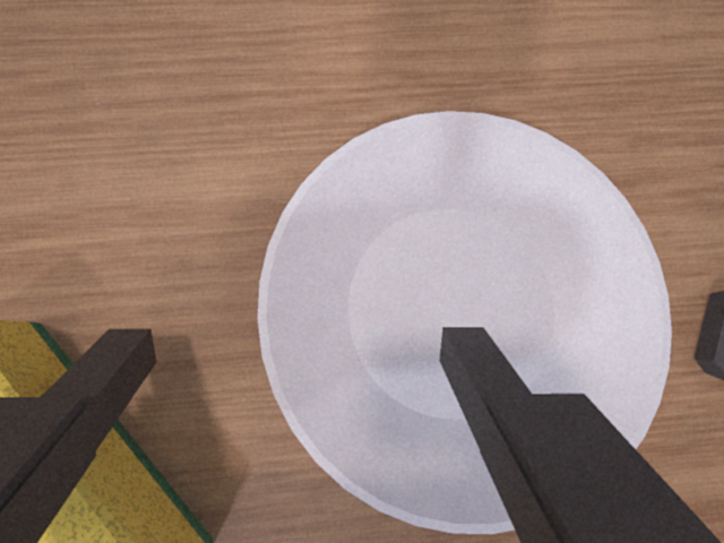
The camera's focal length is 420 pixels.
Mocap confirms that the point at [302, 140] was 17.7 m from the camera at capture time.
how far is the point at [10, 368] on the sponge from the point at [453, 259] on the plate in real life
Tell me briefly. Straight line: 15.4 cm.
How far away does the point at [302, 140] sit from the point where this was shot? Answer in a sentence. I think there's been a mix-up: it looks like 17.7 cm, not 17.7 m.
